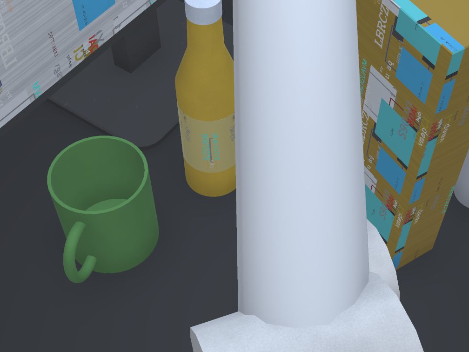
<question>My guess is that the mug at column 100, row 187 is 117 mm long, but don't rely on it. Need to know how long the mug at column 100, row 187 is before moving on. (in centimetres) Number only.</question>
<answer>12.9</answer>
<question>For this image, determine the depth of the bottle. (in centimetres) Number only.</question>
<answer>63.5</answer>
